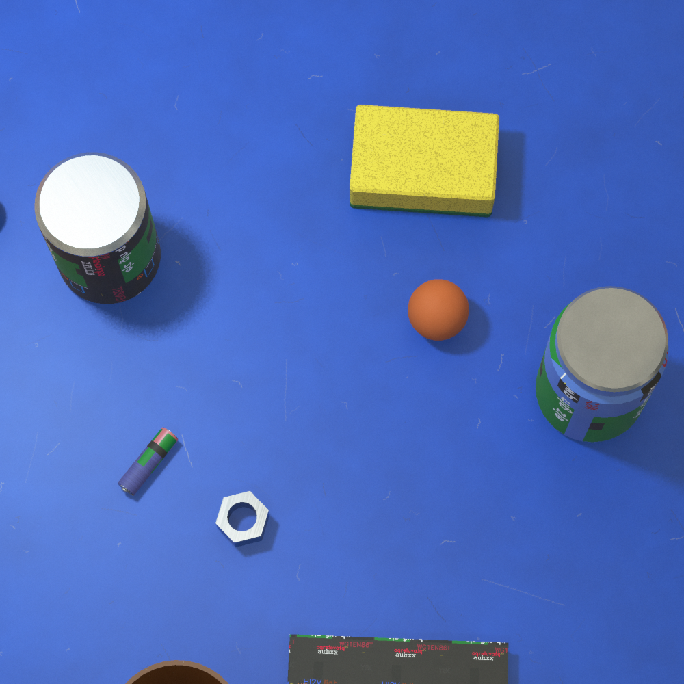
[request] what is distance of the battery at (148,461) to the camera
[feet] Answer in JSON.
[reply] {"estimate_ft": 4.3}
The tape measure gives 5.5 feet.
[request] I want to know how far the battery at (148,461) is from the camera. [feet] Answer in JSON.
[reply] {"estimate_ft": 5.5}
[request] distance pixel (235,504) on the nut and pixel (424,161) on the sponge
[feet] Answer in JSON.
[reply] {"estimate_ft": 1.2}
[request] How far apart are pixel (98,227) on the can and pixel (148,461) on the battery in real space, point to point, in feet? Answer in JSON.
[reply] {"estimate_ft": 0.7}
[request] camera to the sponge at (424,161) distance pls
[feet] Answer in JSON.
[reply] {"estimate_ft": 5.7}
